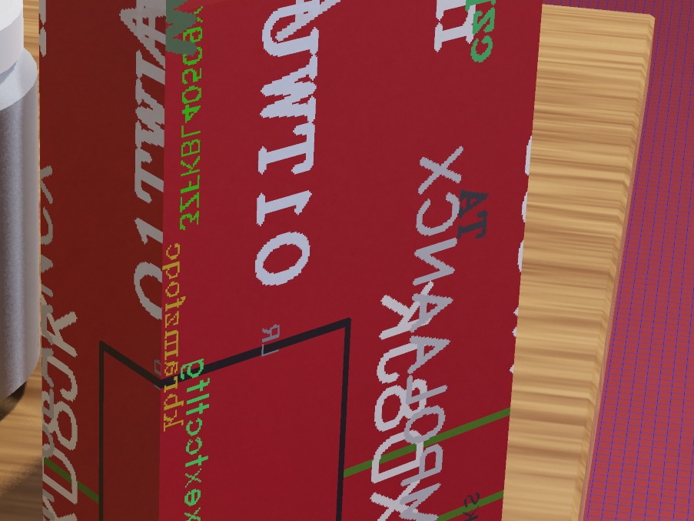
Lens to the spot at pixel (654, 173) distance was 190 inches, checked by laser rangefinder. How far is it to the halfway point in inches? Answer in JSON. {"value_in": 95}
